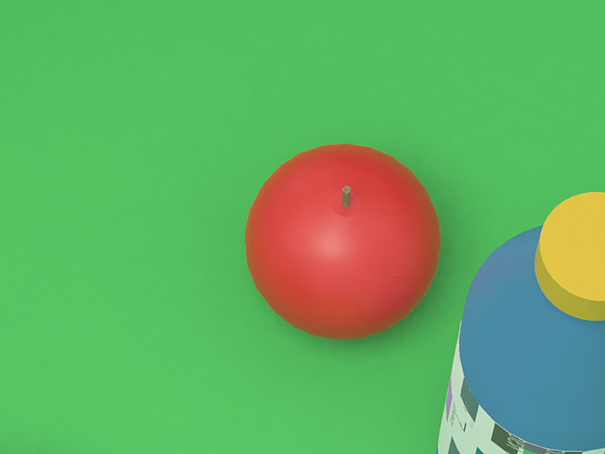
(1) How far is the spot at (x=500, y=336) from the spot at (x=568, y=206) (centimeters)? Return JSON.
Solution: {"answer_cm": 4.6}
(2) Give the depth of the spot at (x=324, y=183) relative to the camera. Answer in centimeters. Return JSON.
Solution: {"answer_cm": 76.9}
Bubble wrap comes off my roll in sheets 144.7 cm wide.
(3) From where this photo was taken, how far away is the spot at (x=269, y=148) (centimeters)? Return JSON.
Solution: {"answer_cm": 83.6}
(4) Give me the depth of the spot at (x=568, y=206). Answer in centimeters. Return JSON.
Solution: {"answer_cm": 63.8}
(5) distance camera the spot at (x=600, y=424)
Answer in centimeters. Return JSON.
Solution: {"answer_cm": 66.9}
